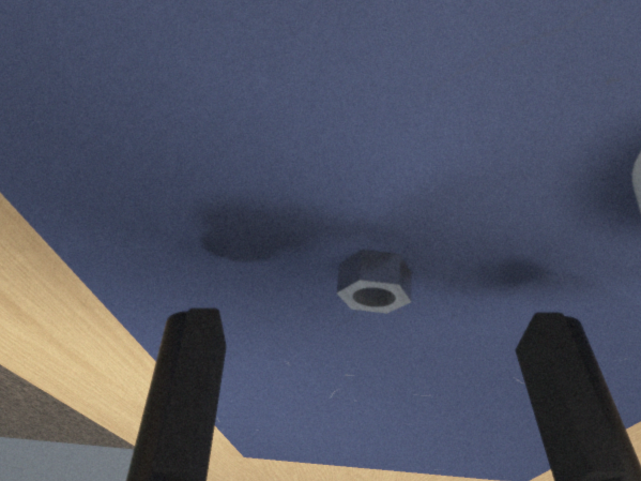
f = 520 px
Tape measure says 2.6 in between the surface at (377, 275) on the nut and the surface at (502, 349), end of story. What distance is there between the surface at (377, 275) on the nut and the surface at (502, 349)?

2.6 in.

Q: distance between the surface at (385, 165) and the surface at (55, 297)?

4.6 in.

